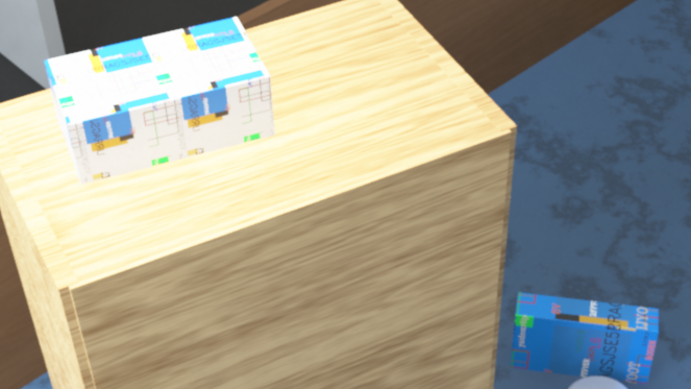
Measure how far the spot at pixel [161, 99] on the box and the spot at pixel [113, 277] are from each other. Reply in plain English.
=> It comes to 152 mm.
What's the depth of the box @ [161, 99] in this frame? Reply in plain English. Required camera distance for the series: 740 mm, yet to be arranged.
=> It's 1039 mm away.
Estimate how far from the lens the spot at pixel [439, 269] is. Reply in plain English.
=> Roughly 1171 mm.
